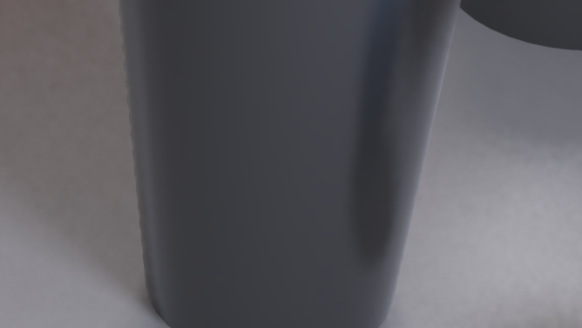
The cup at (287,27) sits 434 millimeters from the camera.
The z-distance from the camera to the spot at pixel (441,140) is 555 millimeters.
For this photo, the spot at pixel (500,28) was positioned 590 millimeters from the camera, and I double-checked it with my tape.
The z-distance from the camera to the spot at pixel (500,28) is 590 millimeters.
